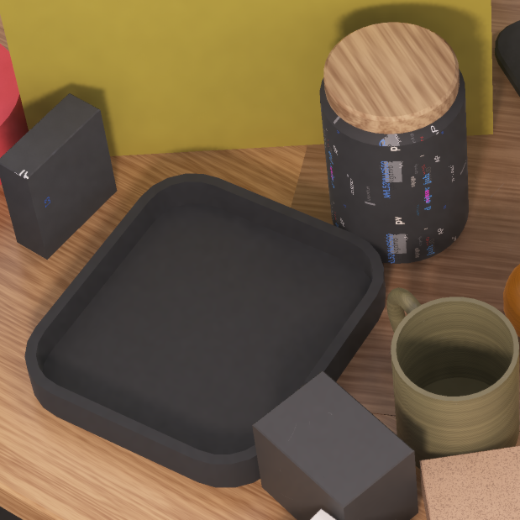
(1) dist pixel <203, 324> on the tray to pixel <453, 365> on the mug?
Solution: That's roughly 0.16 m.
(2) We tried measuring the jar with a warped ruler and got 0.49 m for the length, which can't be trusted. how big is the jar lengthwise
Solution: Maybe 0.15 m.
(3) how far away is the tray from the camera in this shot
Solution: The tray sits about 1.43 m away.
